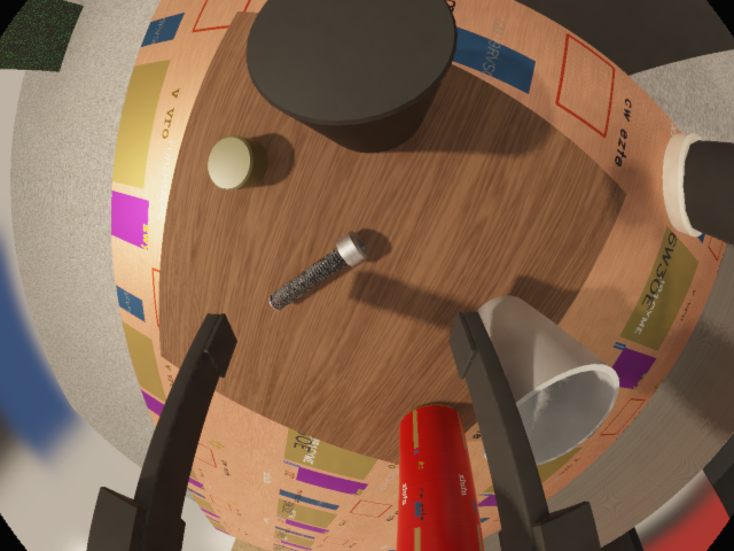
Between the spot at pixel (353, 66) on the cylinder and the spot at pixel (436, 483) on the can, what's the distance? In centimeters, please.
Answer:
roughly 20.1 cm
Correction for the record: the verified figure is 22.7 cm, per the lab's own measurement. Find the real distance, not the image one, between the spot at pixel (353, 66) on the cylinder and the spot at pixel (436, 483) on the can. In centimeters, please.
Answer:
22.7 cm
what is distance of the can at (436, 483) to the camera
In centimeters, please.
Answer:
roughly 14.4 cm
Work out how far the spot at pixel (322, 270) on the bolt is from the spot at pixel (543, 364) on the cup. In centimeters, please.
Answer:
roughly 13.6 cm
